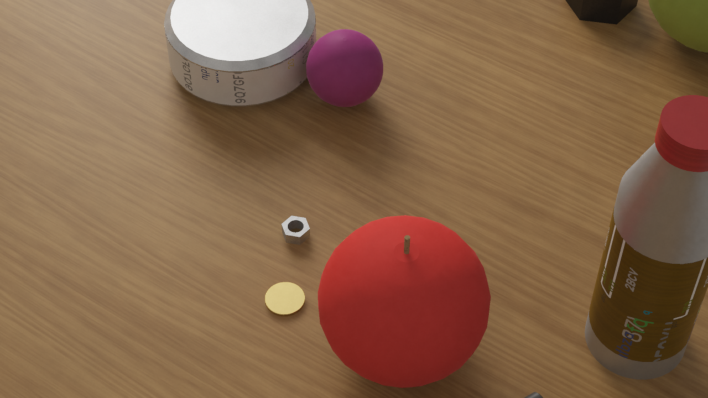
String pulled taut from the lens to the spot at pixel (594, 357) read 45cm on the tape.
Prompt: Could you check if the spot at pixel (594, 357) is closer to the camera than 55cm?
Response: Yes

